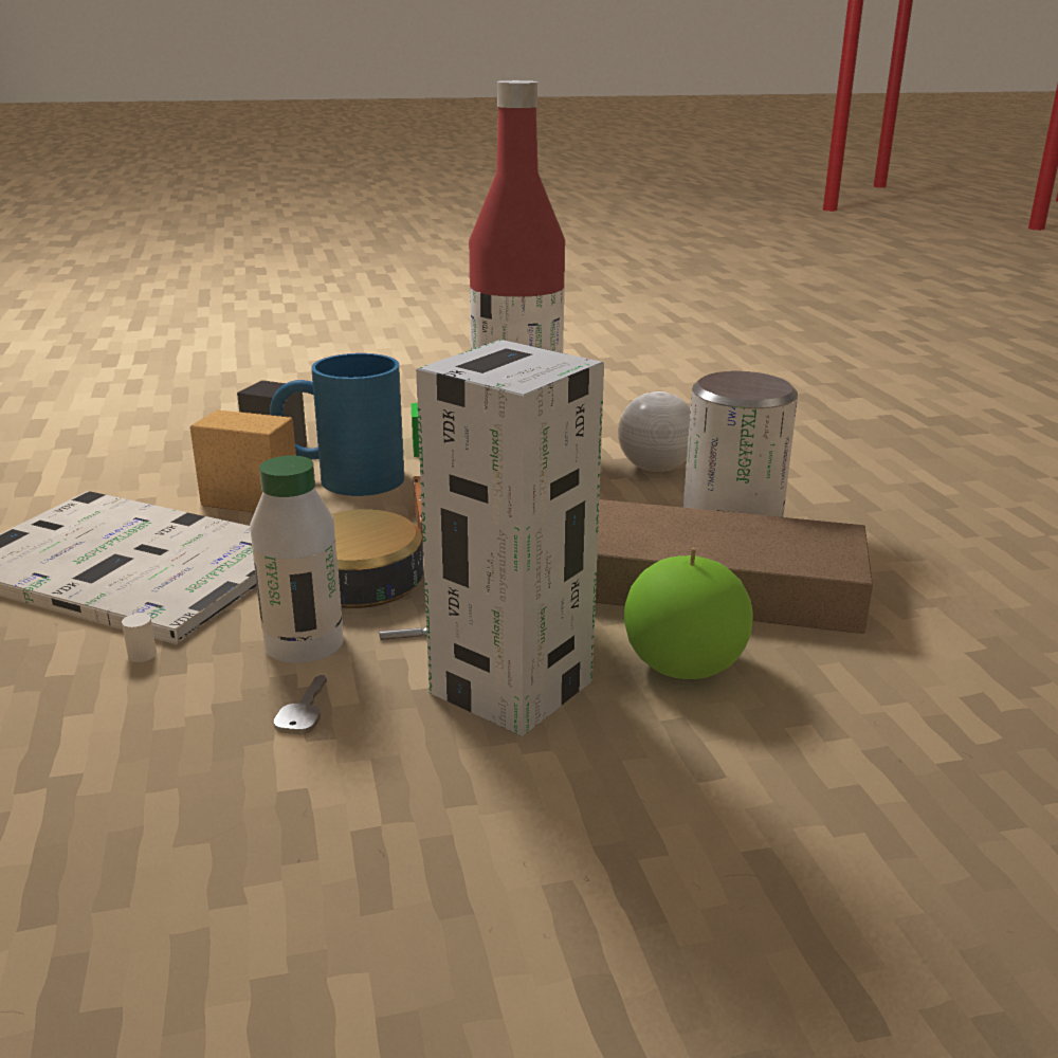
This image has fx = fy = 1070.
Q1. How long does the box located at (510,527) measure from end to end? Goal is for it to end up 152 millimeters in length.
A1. 202 millimeters.

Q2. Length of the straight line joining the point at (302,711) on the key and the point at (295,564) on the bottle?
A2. 83 millimeters.

